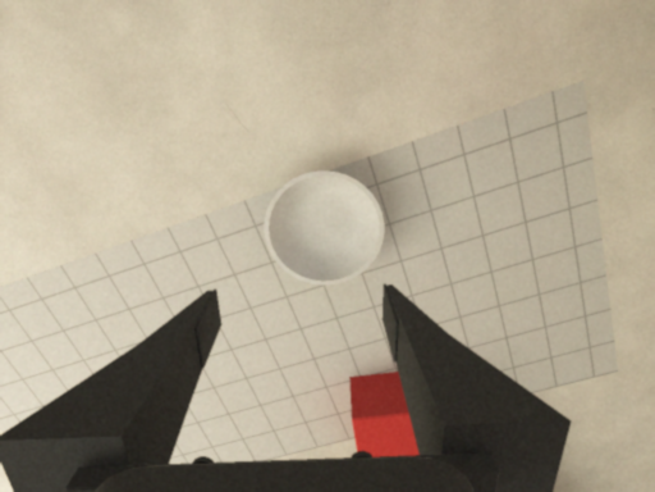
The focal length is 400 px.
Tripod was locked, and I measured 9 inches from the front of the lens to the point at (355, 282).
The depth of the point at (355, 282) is 9 inches.
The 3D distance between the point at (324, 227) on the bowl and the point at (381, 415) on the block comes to 4 inches.
